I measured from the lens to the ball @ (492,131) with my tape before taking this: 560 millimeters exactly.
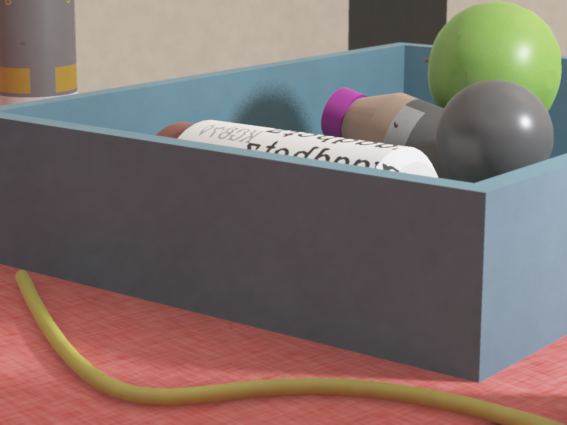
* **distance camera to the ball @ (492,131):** 560 millimeters
